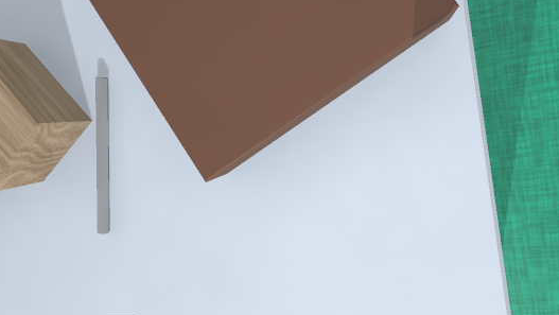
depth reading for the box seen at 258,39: 16.3 centimeters
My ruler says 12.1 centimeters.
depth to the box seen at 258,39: 12.1 centimeters
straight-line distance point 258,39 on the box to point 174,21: 2.8 centimeters
